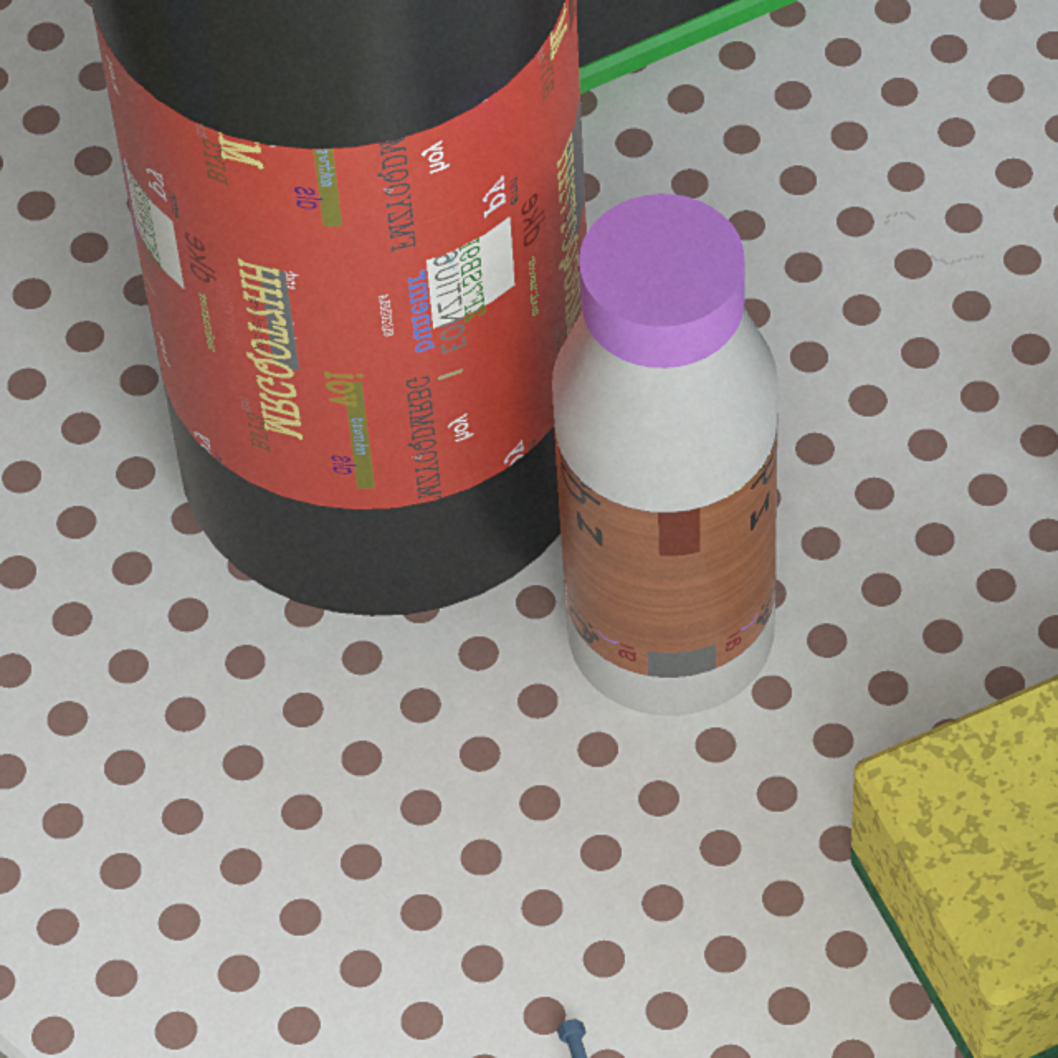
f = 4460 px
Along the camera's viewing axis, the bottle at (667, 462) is 828 mm out.
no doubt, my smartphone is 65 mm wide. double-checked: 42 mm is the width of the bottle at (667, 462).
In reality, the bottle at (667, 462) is 42 mm wide.
